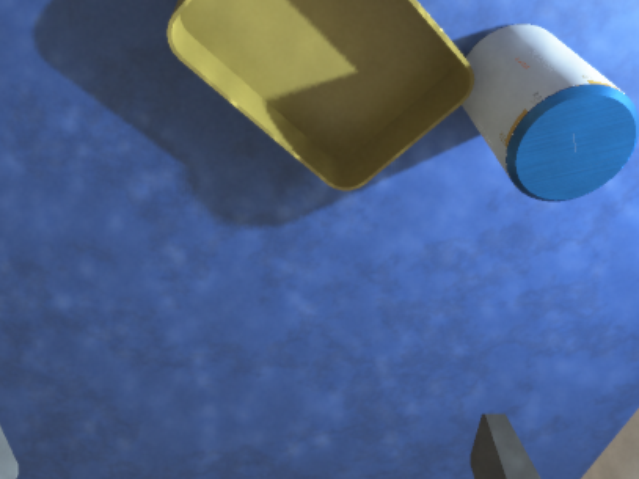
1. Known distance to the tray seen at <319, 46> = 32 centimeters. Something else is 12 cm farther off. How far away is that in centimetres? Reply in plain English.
Going by the figure you gave, it's 44 cm.
